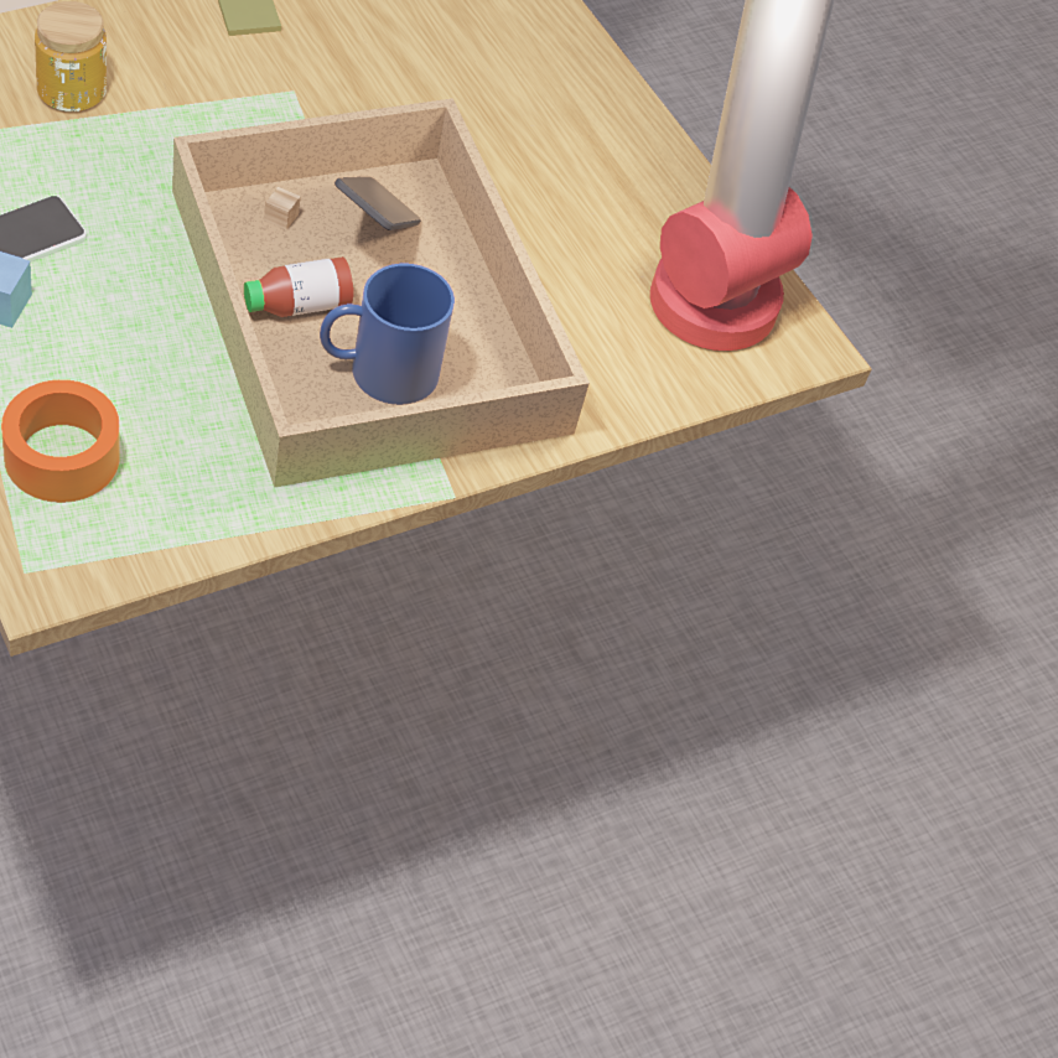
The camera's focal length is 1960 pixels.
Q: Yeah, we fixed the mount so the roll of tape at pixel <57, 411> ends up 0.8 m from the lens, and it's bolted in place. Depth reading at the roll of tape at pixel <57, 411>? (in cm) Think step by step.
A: Distance from the camera = 80.0 cm, as given
There's nothing to calculate: the depth is 80.0 cm.
